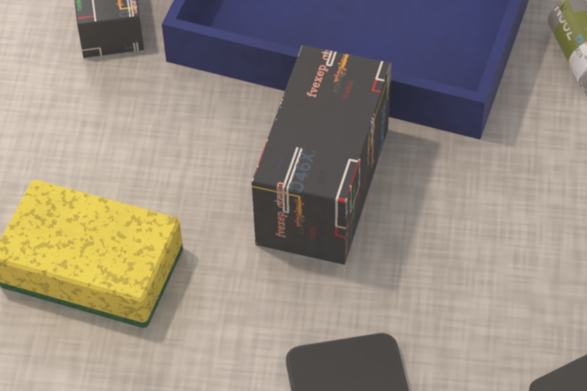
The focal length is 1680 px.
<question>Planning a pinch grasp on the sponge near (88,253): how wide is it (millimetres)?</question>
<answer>74</answer>
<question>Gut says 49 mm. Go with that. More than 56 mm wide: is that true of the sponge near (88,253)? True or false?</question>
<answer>True</answer>
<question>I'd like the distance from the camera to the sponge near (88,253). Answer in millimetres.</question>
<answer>1066</answer>
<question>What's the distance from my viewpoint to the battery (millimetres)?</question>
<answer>1160</answer>
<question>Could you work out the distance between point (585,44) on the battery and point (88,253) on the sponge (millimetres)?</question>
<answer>375</answer>
